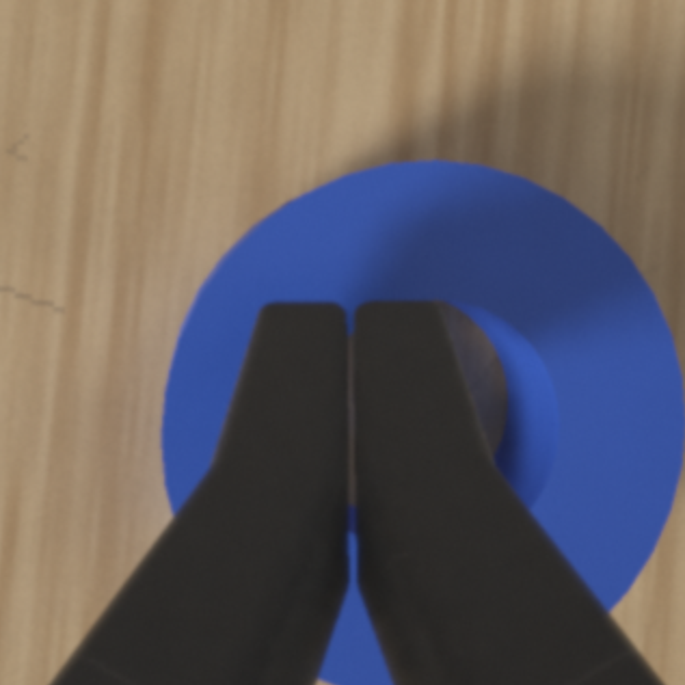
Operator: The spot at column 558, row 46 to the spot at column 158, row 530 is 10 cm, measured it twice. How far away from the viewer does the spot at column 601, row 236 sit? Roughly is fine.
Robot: 13 cm.
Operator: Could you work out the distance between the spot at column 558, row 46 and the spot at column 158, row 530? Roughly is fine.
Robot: 10 cm.
